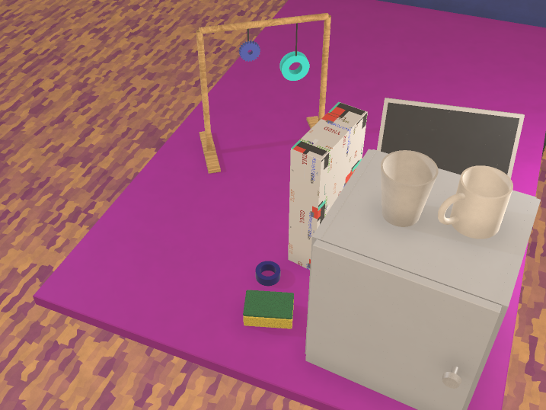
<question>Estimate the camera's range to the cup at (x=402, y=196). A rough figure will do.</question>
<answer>Approx. 92 centimetres</answer>
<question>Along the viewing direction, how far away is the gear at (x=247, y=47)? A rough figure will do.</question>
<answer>Approx. 140 centimetres</answer>
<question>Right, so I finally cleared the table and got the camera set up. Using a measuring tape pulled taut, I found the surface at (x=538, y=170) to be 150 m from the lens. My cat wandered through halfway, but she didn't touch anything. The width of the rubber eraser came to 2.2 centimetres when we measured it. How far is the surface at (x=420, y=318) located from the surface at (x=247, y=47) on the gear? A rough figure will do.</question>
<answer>Approx. 75 centimetres</answer>
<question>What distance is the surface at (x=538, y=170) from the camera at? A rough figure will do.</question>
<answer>150 m can't be right. It looks like about 154 centimetres.</answer>
